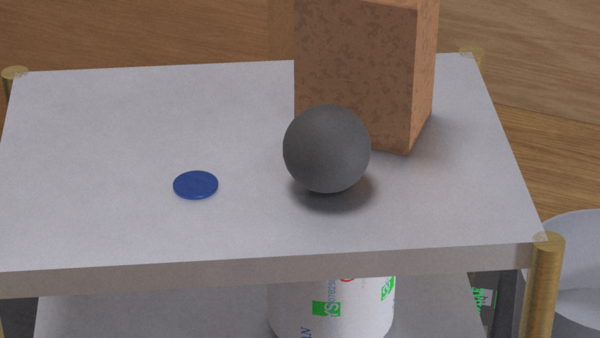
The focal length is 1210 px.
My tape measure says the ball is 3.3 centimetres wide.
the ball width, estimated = 3.3 centimetres
